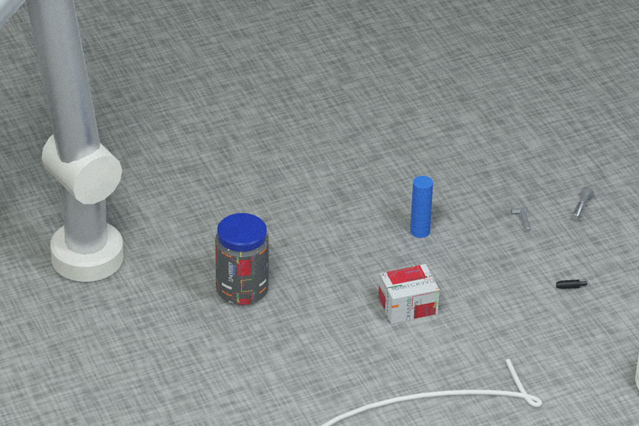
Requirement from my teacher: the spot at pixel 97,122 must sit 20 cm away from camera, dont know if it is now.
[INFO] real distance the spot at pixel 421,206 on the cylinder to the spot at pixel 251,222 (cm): 26
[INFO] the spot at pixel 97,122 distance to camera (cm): 345
